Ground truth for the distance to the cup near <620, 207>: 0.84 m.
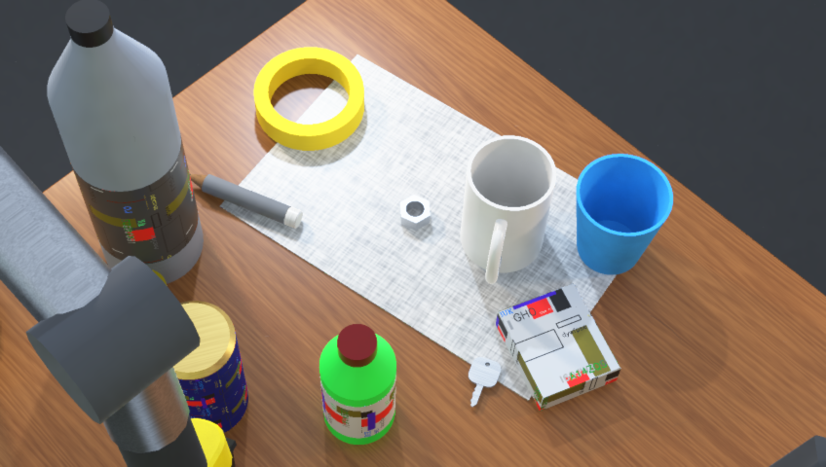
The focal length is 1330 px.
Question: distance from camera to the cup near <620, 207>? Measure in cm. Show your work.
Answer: Distance from the camera ≈ 84.0 cm (from the question)
There's nothing to calculate: the depth is 84.0 cm.
